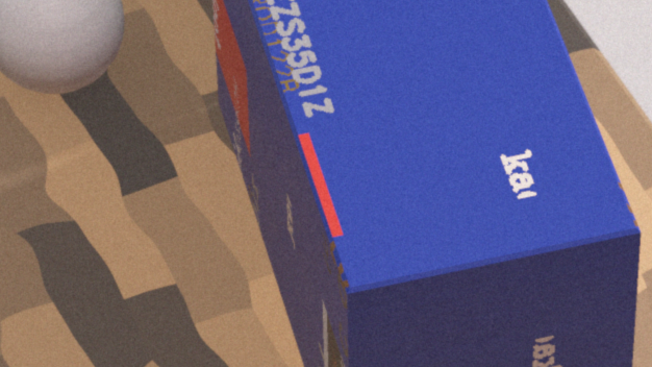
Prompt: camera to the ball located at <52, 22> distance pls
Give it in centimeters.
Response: That's 90.1 cm.

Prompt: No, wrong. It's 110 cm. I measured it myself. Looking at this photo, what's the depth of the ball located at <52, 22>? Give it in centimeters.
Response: It's 110 cm.

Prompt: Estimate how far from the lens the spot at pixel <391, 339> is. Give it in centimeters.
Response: The depth is 98.1 cm.

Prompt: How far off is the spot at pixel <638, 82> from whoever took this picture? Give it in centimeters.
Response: Depth: 257.9 cm.

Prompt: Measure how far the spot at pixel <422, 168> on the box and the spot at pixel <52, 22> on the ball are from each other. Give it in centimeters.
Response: It comes to 15.4 cm.

